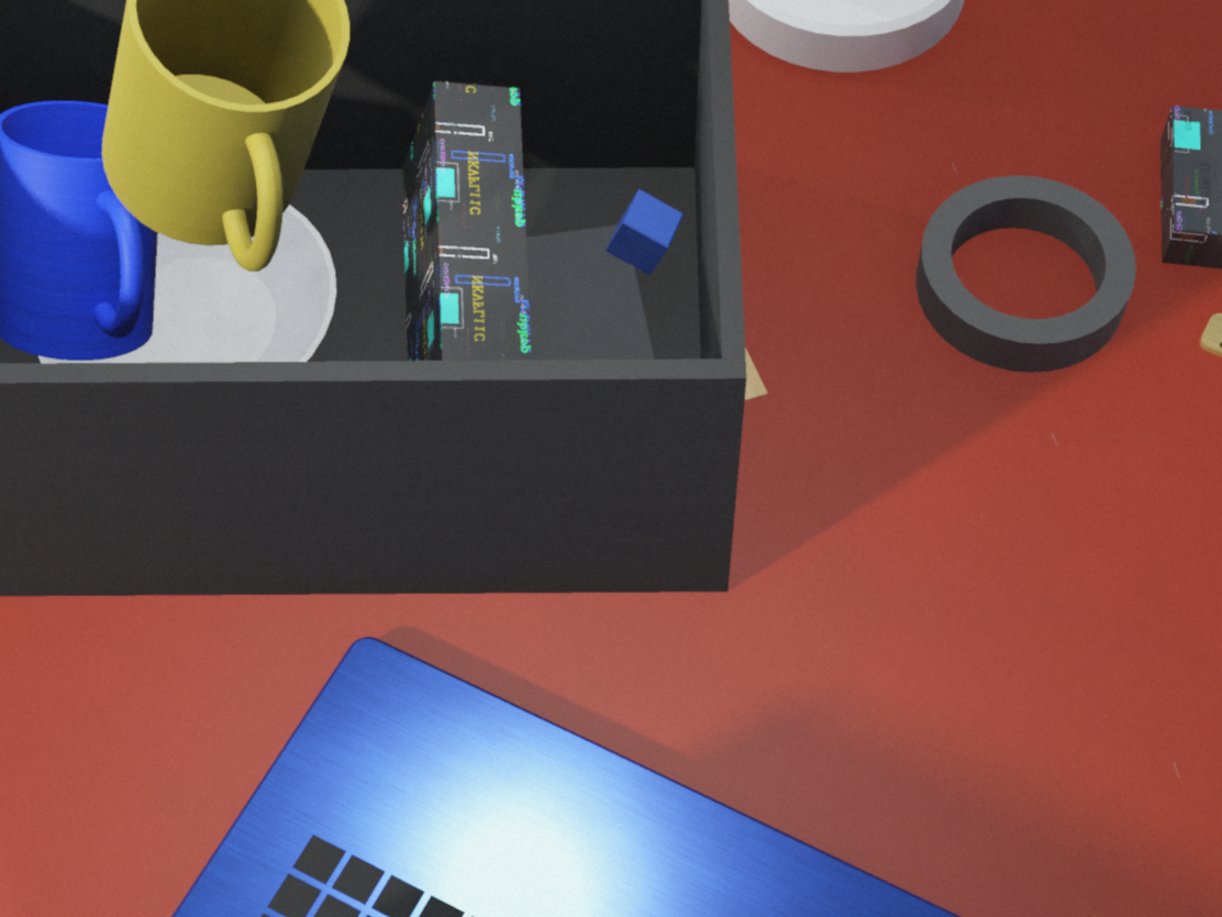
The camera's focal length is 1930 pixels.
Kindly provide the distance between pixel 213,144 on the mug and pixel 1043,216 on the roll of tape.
43 cm

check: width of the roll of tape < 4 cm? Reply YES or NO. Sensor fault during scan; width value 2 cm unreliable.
NO

